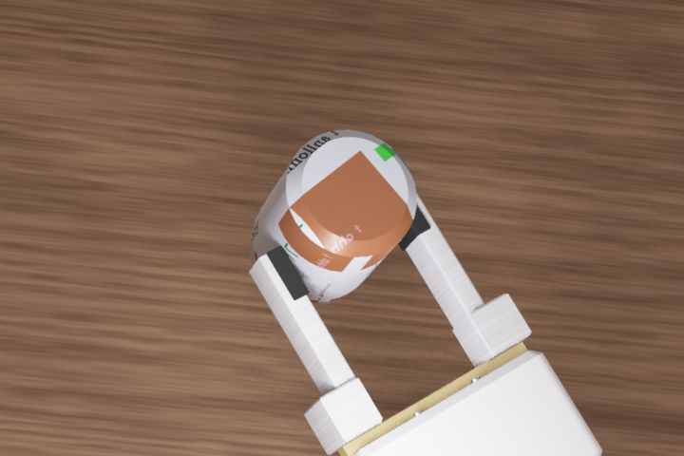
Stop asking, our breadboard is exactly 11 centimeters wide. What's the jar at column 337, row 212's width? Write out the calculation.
Depth ~ 77.5 cm
Endpoints: (280, 178), (389, 251)
Span in pixels = sqrt((389 - 280)**2 + (251 - 178)**2) = 131 px
Focal length ~ 1700 px
Real span = depth * span in pixels / focal length = 77.5 * 131 / 1700 = 6.0 cm
